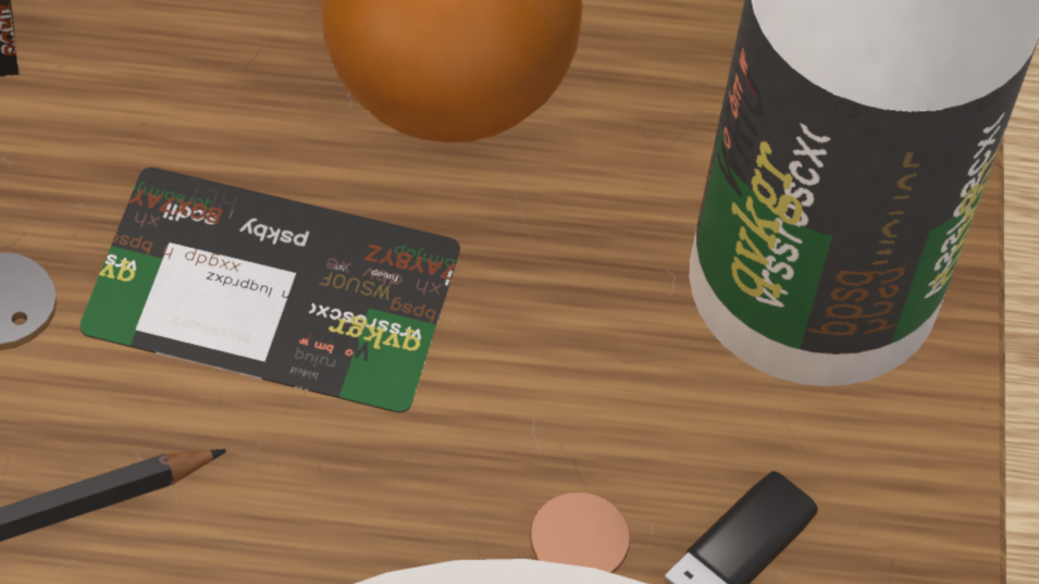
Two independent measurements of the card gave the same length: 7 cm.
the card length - 7 cm
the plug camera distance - 51 cm
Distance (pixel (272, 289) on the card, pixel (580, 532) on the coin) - 8 cm
